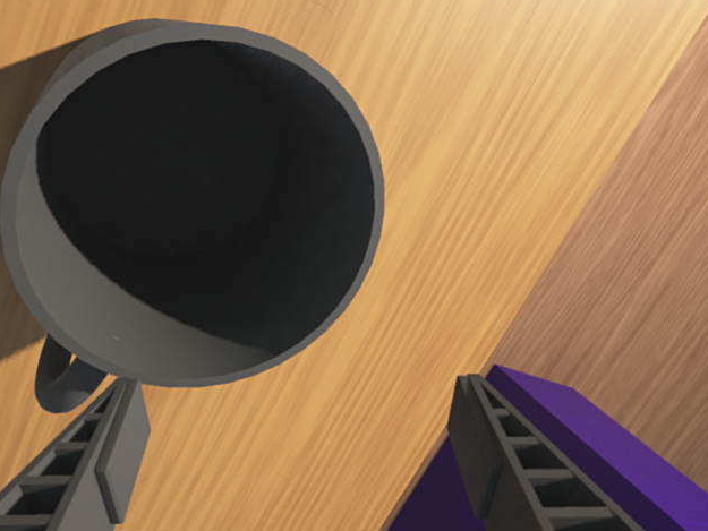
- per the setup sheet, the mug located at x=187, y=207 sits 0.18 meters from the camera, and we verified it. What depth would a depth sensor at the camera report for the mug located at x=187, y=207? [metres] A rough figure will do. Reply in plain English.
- 0.18 meters.
